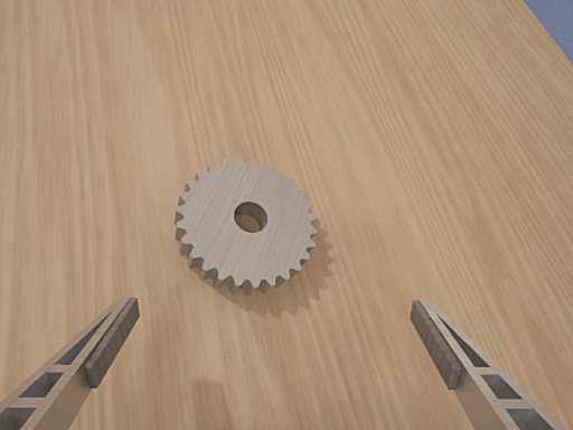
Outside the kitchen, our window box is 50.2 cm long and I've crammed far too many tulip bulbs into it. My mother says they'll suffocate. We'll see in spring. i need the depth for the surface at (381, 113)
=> 21.1 cm
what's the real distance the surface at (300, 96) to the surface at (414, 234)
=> 9.4 cm
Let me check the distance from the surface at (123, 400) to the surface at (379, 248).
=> 11.6 cm
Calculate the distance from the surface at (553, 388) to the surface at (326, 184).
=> 13.8 cm
